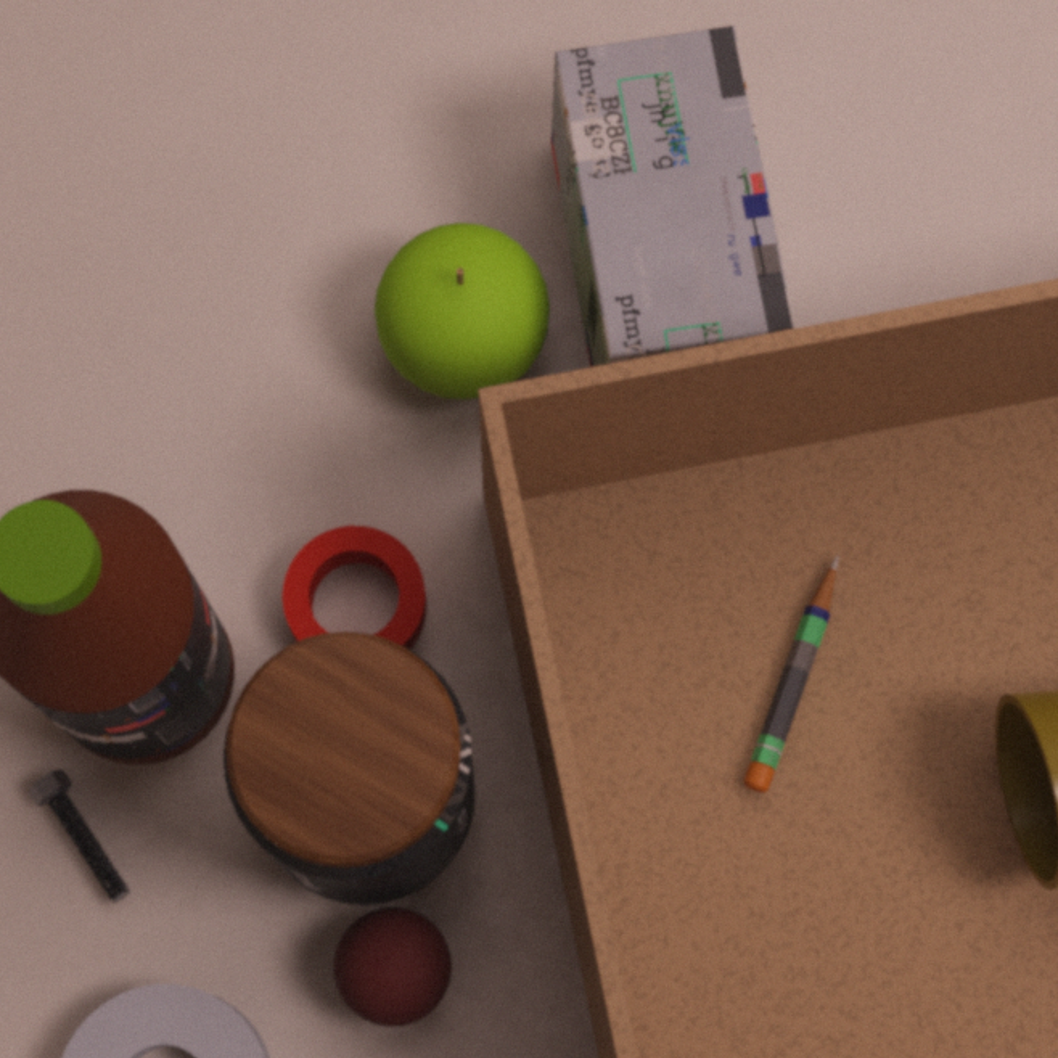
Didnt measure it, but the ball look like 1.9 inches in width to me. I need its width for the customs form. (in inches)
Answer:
1.5 inches.
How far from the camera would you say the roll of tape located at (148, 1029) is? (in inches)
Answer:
28.7 inches.
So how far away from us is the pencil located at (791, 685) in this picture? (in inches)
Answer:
30 inches.
